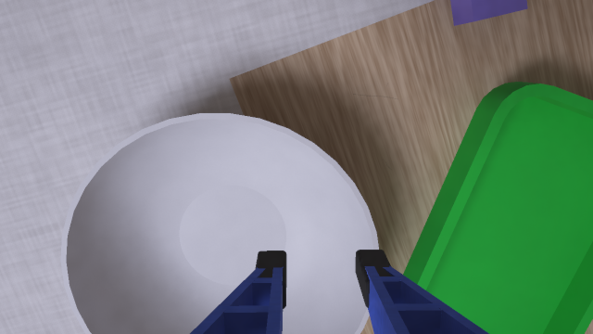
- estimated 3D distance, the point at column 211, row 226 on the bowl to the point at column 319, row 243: 7.3 centimetres
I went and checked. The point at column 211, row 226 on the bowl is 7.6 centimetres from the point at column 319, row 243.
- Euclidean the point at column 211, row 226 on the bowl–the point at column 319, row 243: 7.6 centimetres
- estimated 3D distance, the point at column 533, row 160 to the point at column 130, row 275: 28.6 centimetres
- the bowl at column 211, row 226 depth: 30.6 centimetres
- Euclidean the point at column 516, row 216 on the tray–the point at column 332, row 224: 13.4 centimetres
